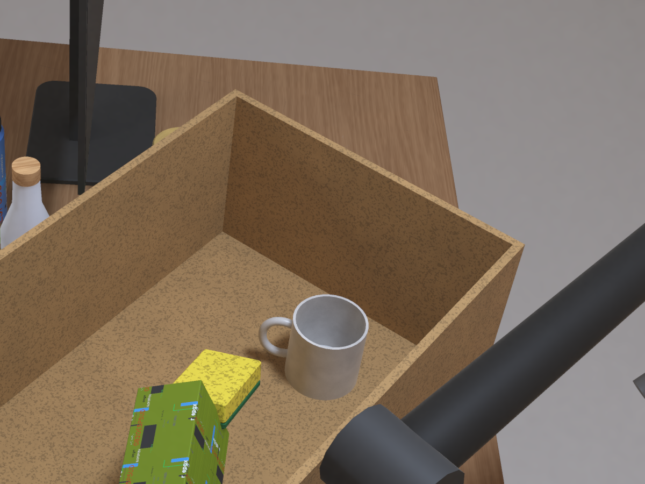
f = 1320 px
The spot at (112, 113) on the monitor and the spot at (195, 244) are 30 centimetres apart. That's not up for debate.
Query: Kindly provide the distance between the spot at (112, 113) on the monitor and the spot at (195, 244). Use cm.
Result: 30 centimeters
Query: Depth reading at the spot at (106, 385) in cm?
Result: roughly 151.9 centimeters
